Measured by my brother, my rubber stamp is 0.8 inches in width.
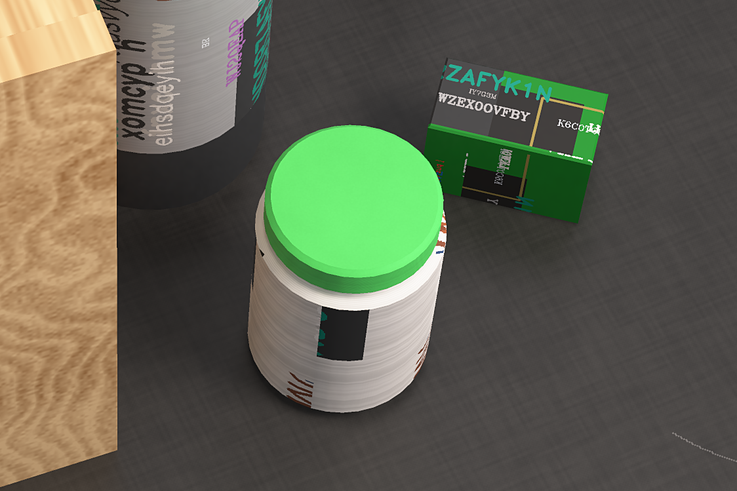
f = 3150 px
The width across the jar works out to 2.6 inches.
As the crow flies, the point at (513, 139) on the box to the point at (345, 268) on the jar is 5 inches.
